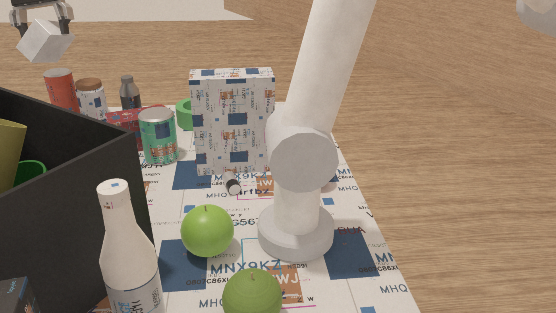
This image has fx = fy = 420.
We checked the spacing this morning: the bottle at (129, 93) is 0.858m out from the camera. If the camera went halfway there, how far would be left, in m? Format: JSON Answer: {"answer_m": 0.429}
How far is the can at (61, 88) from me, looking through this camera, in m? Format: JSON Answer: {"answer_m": 0.856}
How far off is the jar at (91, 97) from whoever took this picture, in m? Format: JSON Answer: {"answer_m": 0.852}
